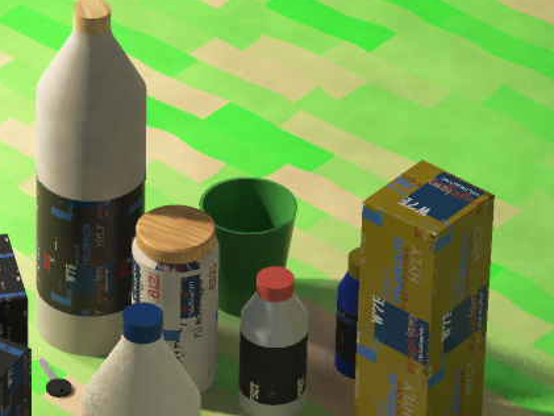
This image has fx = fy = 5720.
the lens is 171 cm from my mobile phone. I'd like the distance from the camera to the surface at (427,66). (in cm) That's 500 cm.
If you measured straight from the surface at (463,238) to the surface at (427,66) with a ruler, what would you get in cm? Estimated: 58 cm.
